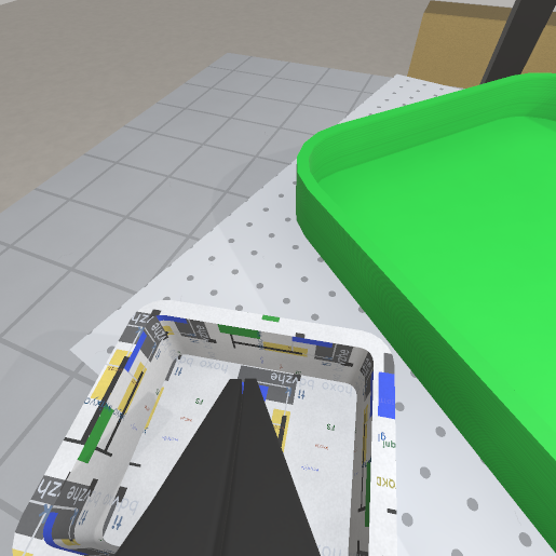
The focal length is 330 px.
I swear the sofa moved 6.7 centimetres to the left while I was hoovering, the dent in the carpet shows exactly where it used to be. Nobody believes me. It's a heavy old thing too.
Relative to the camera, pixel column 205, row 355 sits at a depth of 15 centimetres.
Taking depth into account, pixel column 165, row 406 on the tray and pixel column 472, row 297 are 15.8 centimetres apart.
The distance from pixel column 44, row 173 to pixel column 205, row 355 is 189.7 centimetres.
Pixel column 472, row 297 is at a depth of 16.9 centimetres.
